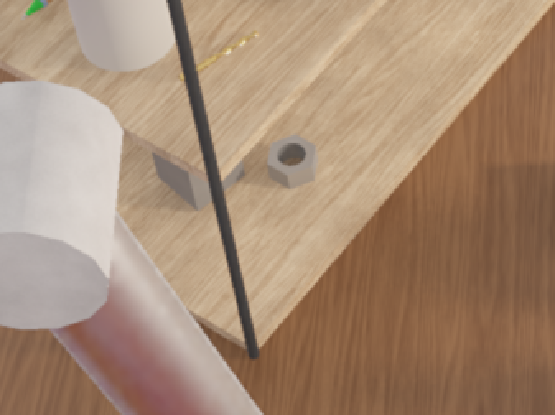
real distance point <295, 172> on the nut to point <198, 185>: 8 centimeters
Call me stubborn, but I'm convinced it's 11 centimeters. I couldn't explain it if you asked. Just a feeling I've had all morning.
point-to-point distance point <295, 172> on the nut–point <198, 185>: 8 centimeters
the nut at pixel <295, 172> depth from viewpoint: 148 centimeters
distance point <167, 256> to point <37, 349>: 13 centimeters
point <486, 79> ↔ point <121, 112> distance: 41 centimeters
